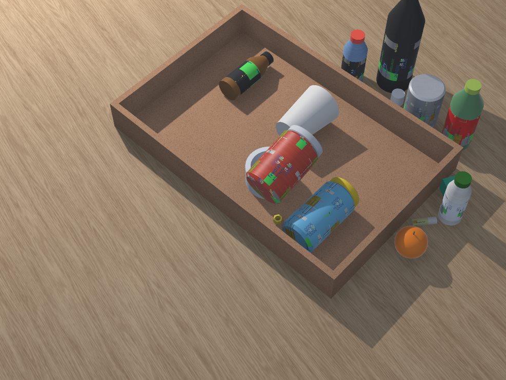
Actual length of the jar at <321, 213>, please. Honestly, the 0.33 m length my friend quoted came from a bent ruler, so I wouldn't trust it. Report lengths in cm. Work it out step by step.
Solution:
Depth ~ 155.9 cm
Edges: (294, 240), (351, 184)
Size in pixels = sqrt((351 - 294)**2 + (240 - 184)**2) = 80 px
Focal length ~ 830 px
True size = depth * size in pixels / focal length = 155.9 * 80 / 830 = 15.0 cm
